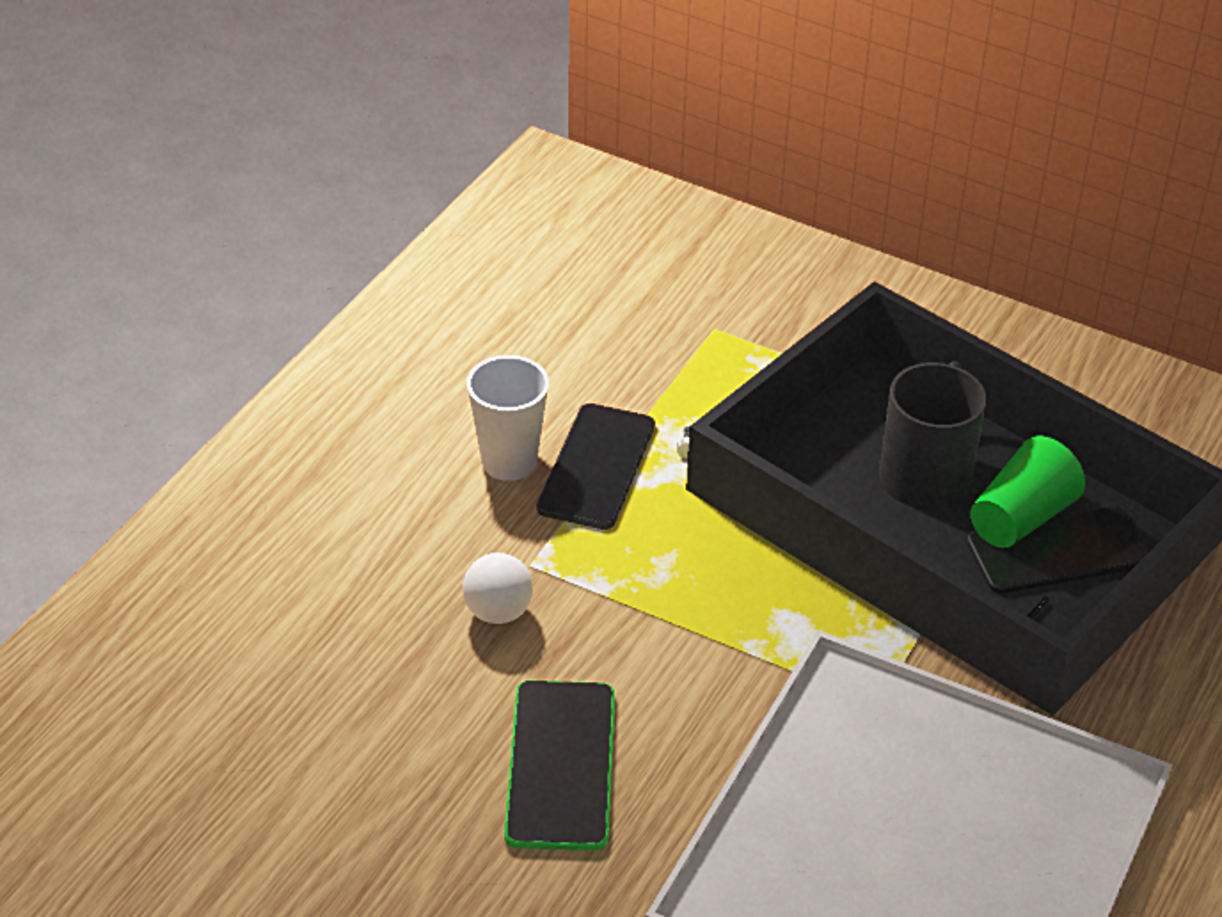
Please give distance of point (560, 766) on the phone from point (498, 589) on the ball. about 0.16 m
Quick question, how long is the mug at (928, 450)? about 0.12 m
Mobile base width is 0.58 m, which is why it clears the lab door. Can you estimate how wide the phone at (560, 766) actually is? about 0.08 m
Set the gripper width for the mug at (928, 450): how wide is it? about 0.08 m
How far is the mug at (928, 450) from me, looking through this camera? about 1.96 m
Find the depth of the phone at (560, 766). about 1.79 m
